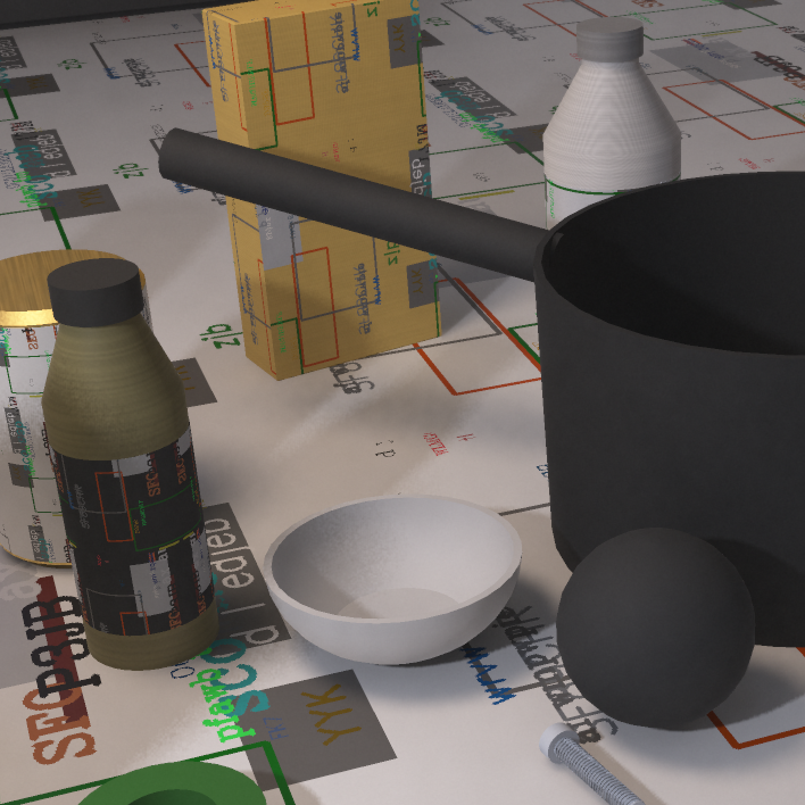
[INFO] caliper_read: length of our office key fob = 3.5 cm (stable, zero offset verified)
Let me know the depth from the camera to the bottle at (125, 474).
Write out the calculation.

Physical span ≈ 14.8 cm
Opposite edges: (88, 259), (162, 667)
Span in the image = √((162 - 88)² + (667 - 259)²) = 415 px
Focal length ≈ 1770 px
Depth = focal length · physical span / span in the image = 1770 · 14.8 / 415 = 63.1 cm
